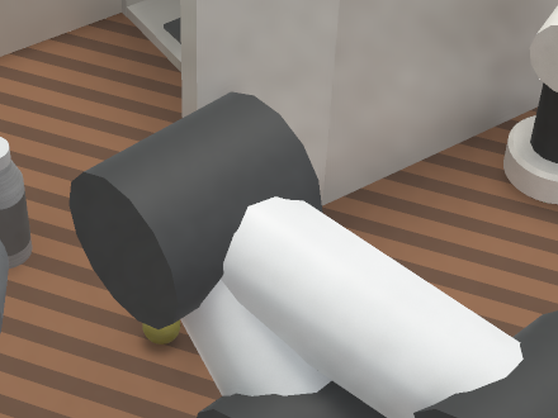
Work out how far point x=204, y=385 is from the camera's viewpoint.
104.3 cm

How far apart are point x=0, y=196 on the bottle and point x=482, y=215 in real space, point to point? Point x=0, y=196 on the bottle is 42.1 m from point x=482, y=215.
I think there's been a mix-up: it looks like 42.1 cm, not 42.1 m.

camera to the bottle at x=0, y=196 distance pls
106.4 cm

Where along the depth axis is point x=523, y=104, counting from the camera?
128 cm

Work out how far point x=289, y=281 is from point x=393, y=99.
44.8 cm

